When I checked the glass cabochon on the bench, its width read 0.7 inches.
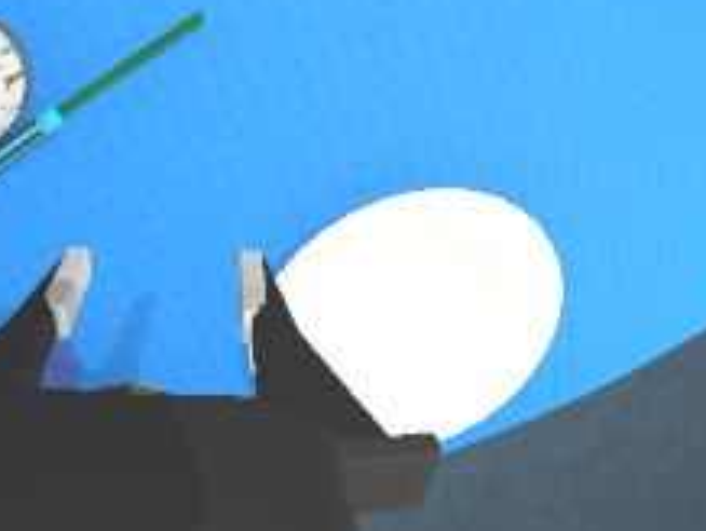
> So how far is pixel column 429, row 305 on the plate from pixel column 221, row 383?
Approximately 5.2 inches.
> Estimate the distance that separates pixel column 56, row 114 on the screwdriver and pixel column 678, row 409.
Approximately 71.8 inches.
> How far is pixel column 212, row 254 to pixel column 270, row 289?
Approximately 6.2 inches.
